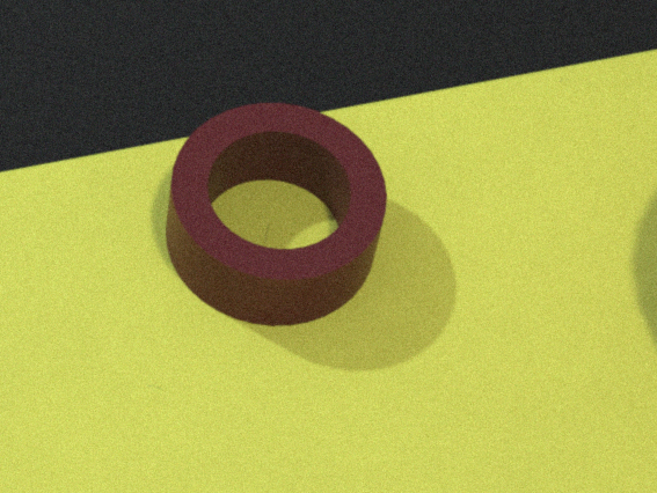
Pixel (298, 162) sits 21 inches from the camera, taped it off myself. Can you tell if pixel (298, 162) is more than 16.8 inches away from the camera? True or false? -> True.
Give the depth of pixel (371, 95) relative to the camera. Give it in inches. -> 64.6 inches.
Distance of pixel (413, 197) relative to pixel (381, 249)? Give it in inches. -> 0.7 inches.
